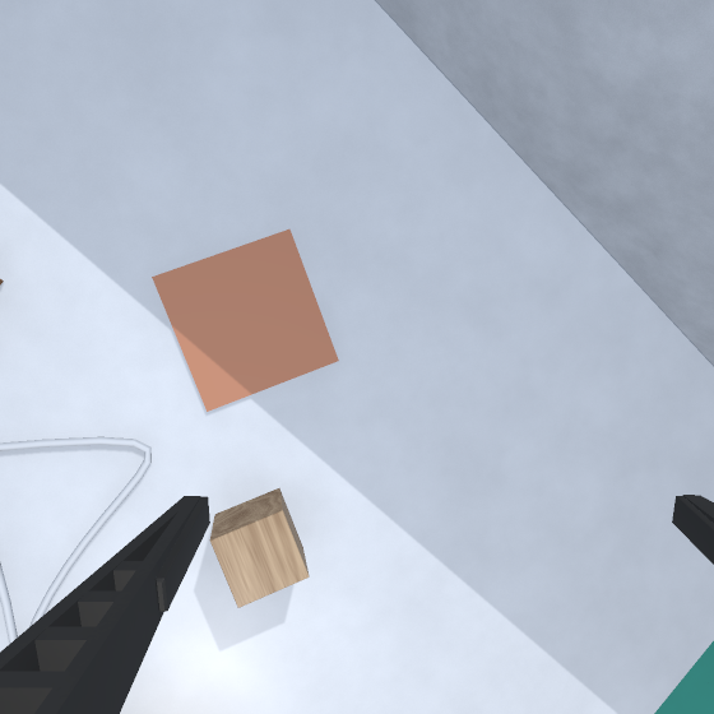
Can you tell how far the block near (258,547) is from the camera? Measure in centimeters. about 34.3 cm
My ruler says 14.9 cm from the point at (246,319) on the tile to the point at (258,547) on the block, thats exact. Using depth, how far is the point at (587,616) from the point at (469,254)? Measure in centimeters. about 30.3 cm
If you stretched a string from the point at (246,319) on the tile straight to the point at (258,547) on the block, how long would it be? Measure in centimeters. 14.9 cm
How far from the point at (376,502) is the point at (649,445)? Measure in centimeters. about 22.4 cm
